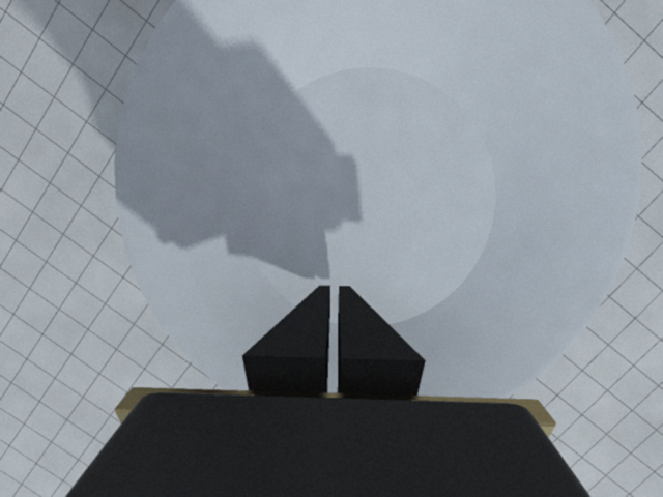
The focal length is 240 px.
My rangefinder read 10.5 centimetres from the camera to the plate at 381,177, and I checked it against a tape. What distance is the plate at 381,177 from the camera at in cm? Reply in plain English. It's 10.5 centimeters away.
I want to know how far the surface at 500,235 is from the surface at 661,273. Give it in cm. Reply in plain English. 8 centimeters
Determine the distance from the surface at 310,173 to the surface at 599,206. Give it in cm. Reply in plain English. Straight line: 11.4 centimeters.
